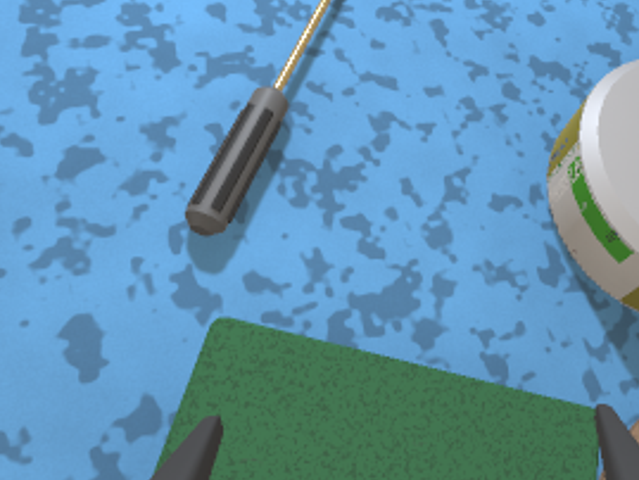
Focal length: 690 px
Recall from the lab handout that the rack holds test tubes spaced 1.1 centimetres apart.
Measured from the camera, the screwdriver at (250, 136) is 20.5 centimetres away.
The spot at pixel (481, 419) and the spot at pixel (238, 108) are 12.2 centimetres apart.
